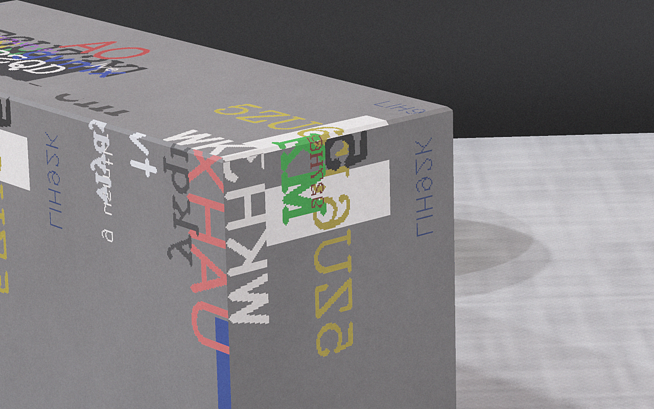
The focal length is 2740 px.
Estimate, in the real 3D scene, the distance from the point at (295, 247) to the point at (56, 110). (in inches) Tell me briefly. The distance from the point at (295, 247) to the point at (56, 110) is 2.6 inches.
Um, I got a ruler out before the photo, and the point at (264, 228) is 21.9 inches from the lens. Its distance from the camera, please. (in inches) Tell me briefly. The z-distance from the camera to the point at (264, 228) is 21.9 inches.
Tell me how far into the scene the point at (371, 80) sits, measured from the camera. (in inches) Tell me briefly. The depth of the point at (371, 80) is 38.7 inches.
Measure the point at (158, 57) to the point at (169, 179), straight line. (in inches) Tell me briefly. From the point at (158, 57) to the point at (169, 179) it is 3.2 inches.
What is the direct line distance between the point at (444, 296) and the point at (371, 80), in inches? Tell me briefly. Going straight from the point at (444, 296) to the point at (371, 80) covers 15.5 inches.
